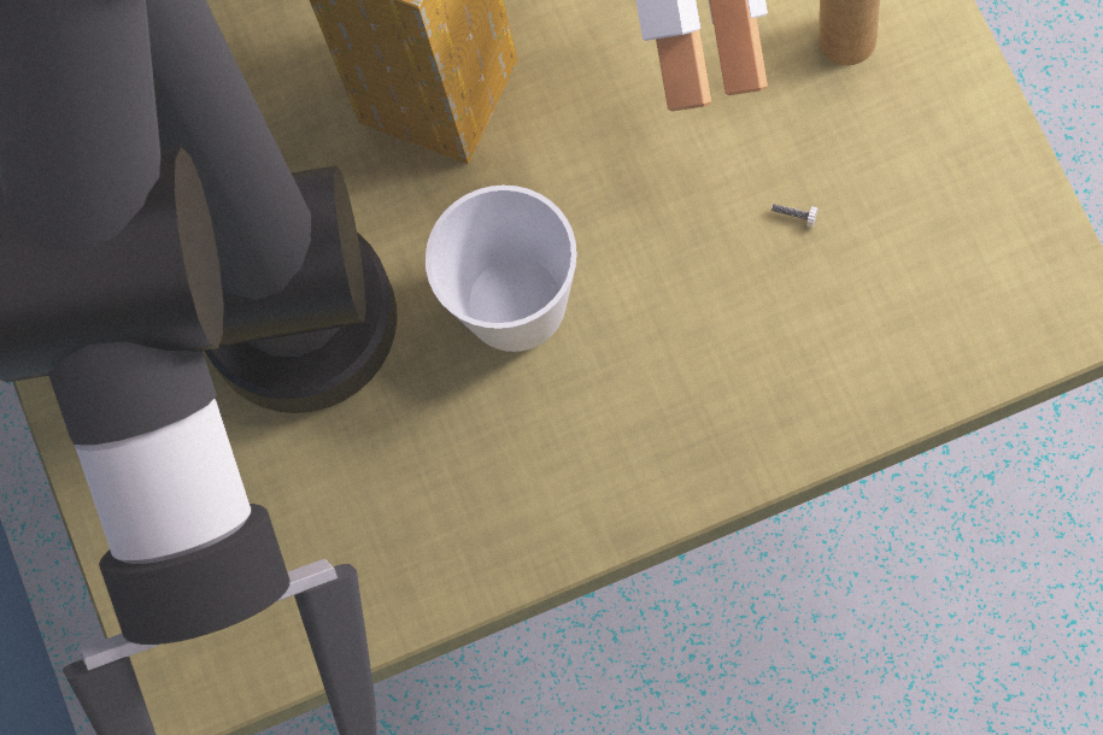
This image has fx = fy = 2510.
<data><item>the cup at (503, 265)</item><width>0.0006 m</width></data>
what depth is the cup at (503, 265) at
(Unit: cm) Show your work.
0.0006 m can't be right, so I'll go by the picture.
Physical size ≈ 8.8 cm
Edge pixels: (450, 206), (562, 317)
Size in the image = √((562 − 450)² + (317 − 206)²) = 158 px
Depth = focal length × physical size / size in the image = 2510 × 8.8 / 158 = 139.8 cm
